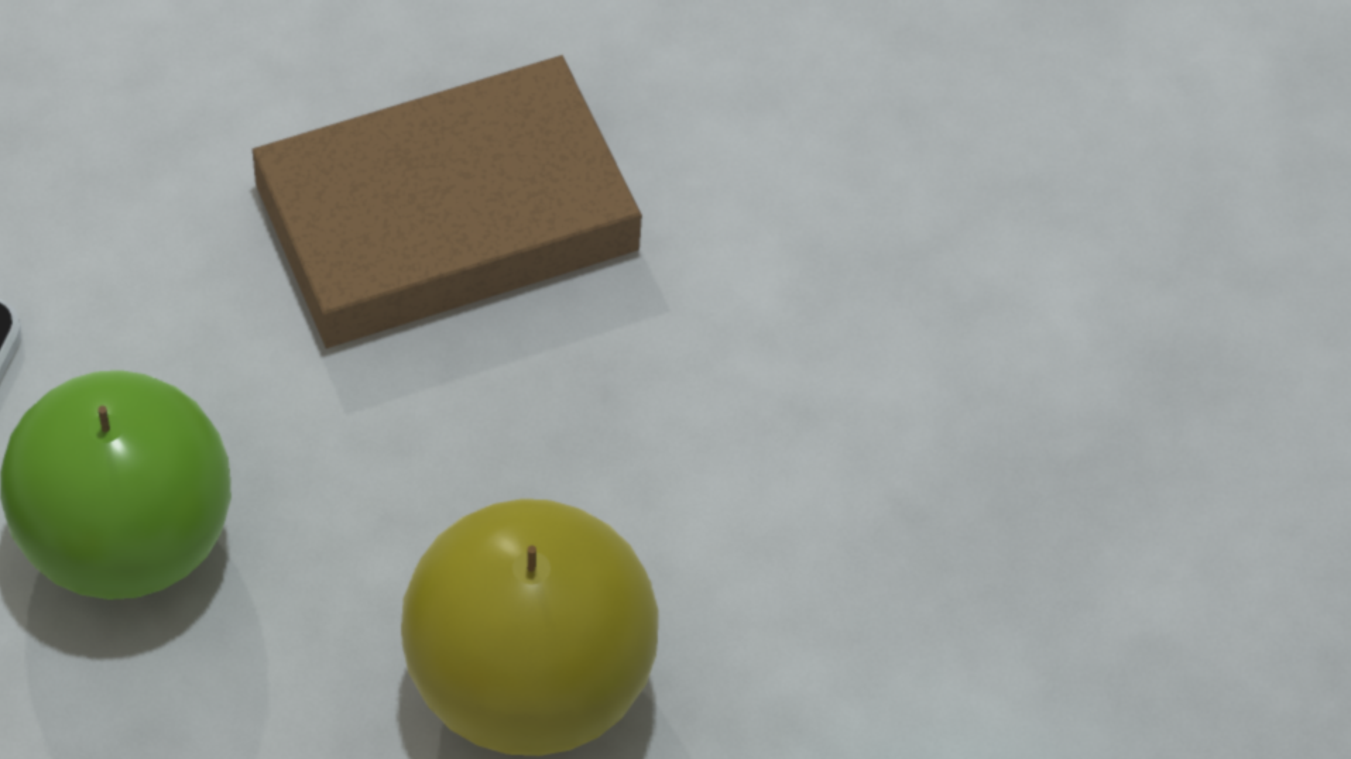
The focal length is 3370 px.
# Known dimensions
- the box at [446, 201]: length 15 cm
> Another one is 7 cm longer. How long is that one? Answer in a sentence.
That comes to 22 cm.
